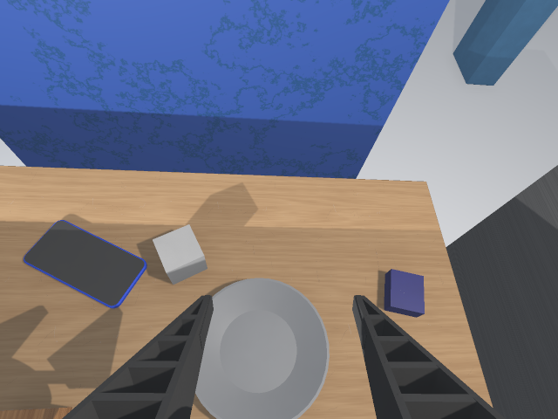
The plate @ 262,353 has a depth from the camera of 415 millimeters.
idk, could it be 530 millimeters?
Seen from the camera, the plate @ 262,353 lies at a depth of 415 millimeters.
